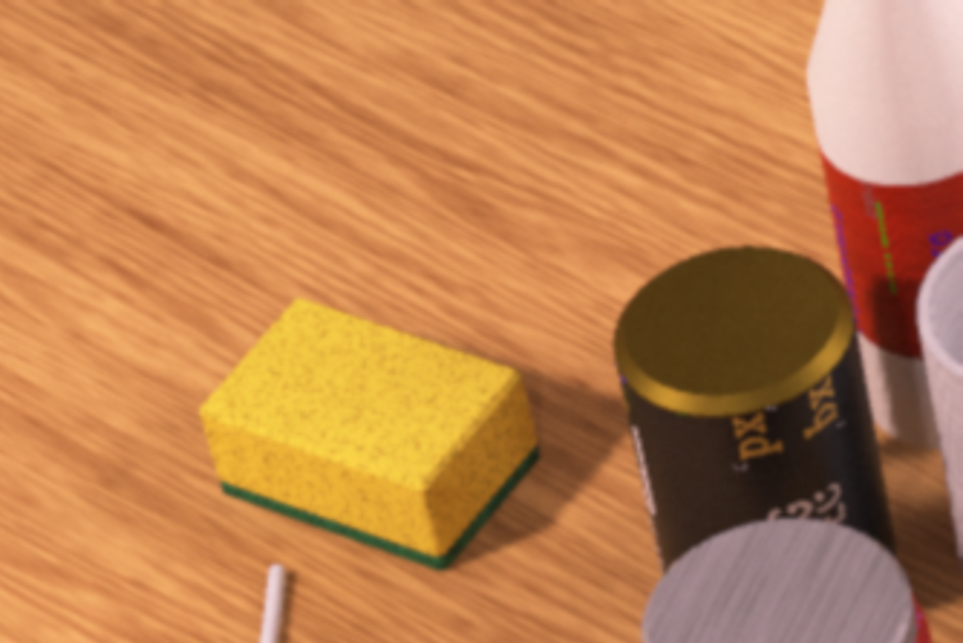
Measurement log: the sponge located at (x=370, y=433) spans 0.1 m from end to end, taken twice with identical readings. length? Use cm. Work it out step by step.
True size = 10.0 cm, as given
Answer: 10.0 cm
